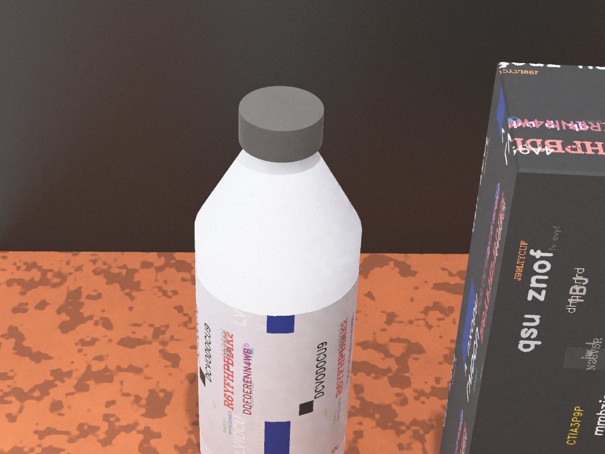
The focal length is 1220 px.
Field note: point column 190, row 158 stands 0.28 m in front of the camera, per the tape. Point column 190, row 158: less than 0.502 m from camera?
Yes
